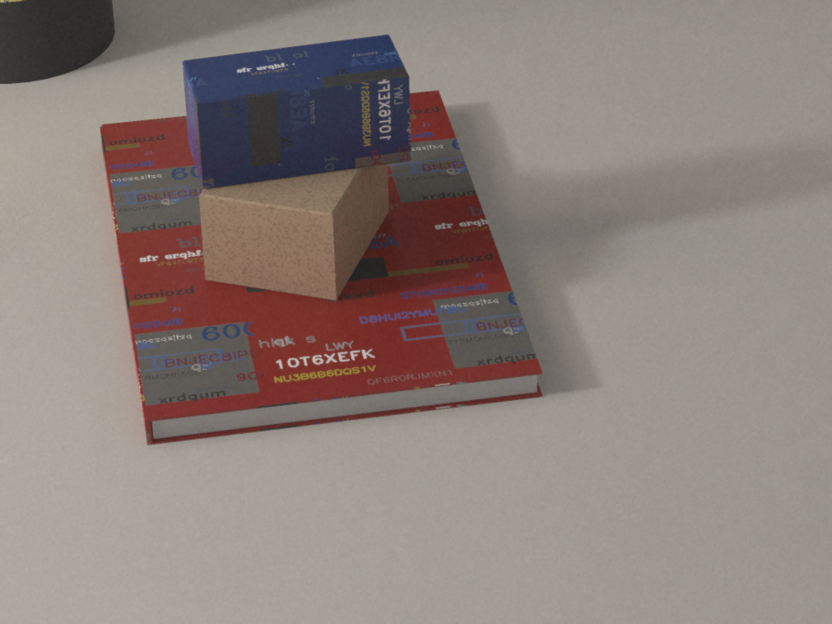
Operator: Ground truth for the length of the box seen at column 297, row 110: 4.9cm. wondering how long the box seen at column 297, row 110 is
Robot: 4.9cm.
